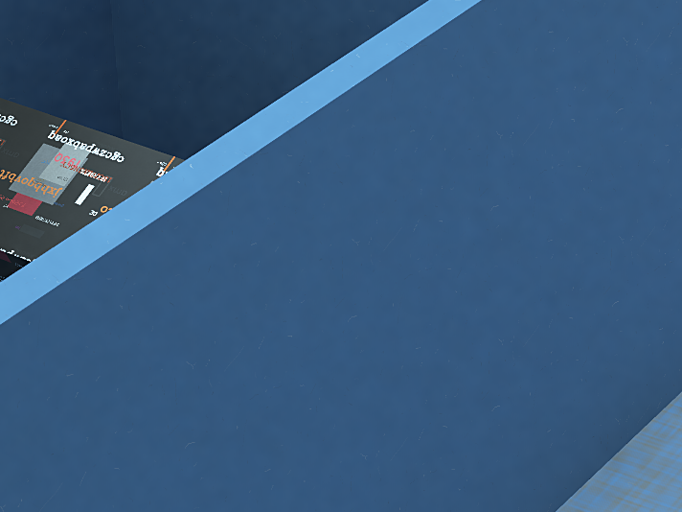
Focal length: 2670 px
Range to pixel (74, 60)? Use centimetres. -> approximately 111.6 centimetres
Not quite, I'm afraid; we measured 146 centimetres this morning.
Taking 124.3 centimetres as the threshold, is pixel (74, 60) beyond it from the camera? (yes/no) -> yes
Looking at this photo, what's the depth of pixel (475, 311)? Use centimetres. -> approximately 112.2 centimetres
